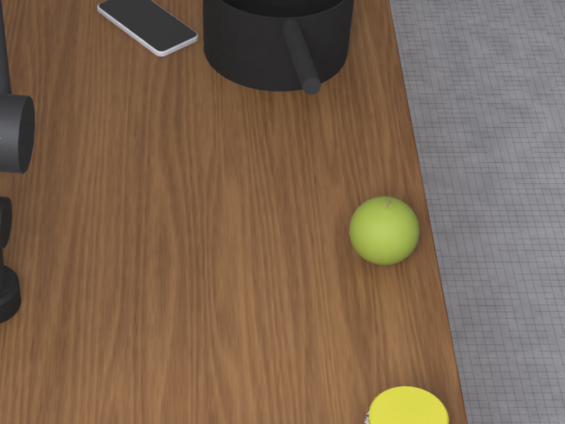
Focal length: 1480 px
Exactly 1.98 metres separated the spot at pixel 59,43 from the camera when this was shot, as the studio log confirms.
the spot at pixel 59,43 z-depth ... 1.98 metres
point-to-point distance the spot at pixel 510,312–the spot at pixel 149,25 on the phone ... 0.93 metres
